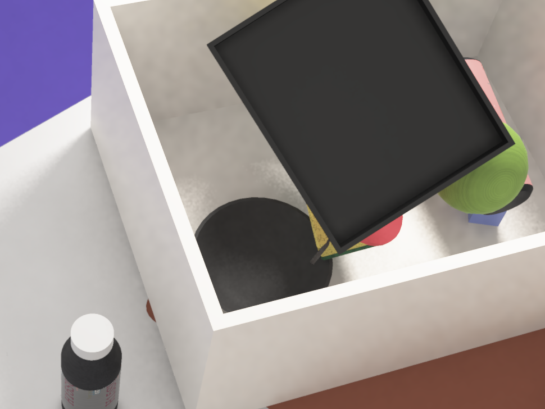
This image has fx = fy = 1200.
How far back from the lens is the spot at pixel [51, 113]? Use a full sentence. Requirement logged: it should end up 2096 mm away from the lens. Relative to the camera, the spot at pixel [51, 113] sits at a depth of 2005 mm.
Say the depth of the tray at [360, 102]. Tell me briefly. The camera depth at the tray at [360, 102] is 908 mm.
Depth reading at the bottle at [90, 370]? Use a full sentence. Along the camera's viewing axis, the bottle at [90, 370] is 853 mm out.
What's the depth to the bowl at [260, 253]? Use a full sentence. Along the camera's viewing axis, the bowl at [260, 253] is 1030 mm out.
